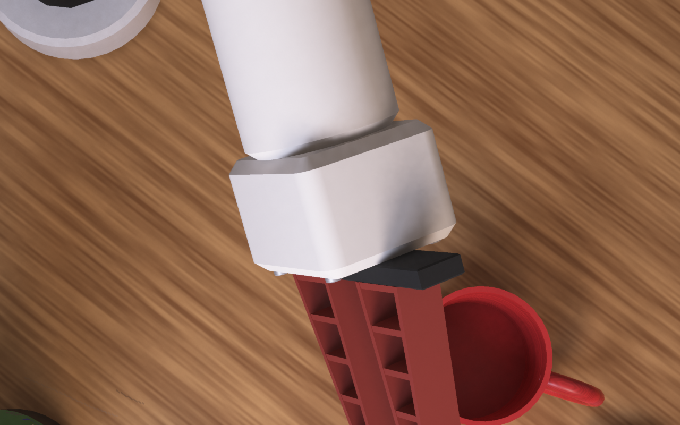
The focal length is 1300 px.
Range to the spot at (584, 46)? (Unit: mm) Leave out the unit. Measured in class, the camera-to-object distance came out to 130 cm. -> 1300
